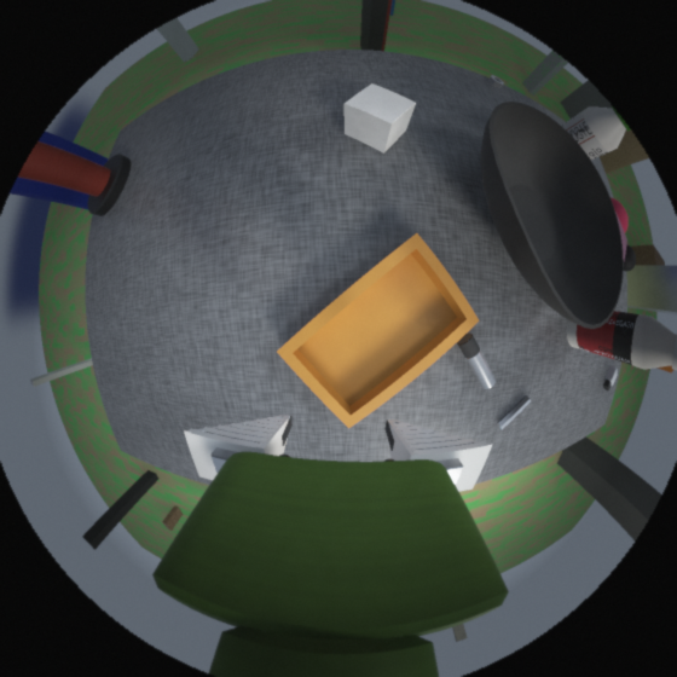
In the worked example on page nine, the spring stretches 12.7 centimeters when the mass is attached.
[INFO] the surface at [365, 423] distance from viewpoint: 17.5 centimeters
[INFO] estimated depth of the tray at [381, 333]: 15.9 centimeters
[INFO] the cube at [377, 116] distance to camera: 9.8 centimeters
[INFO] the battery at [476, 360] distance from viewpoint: 14.9 centimeters
